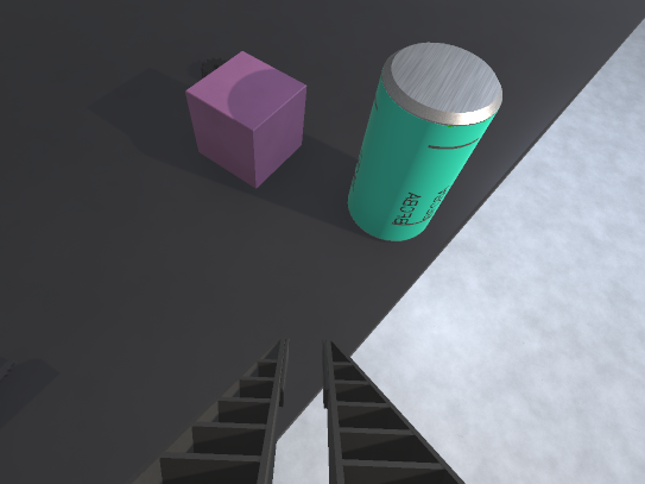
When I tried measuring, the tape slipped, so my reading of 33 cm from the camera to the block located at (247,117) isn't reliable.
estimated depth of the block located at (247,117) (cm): 26.8
